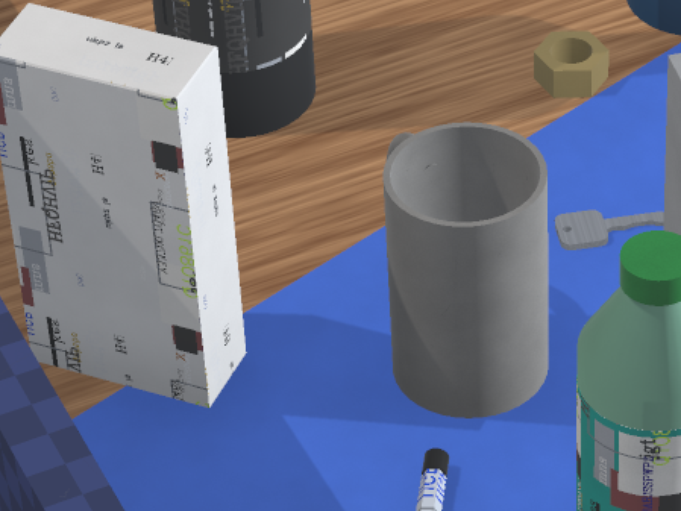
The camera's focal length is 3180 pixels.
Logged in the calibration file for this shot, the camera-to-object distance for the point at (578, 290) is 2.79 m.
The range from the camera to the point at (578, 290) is 2.79 m.
